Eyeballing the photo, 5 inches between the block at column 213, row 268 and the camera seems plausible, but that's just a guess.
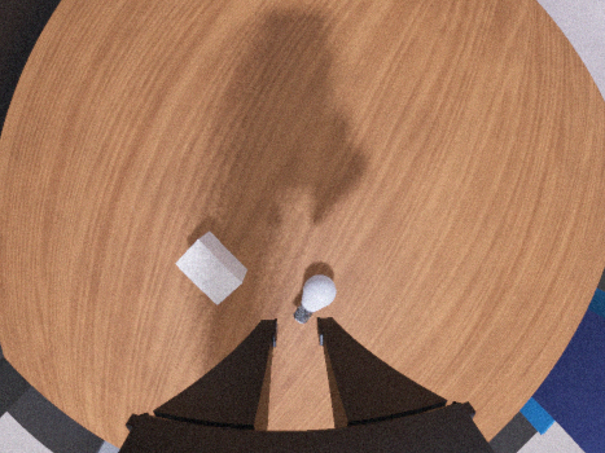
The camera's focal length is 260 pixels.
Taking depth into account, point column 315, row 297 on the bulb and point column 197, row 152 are 6 inches apart.
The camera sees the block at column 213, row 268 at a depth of 7 inches.
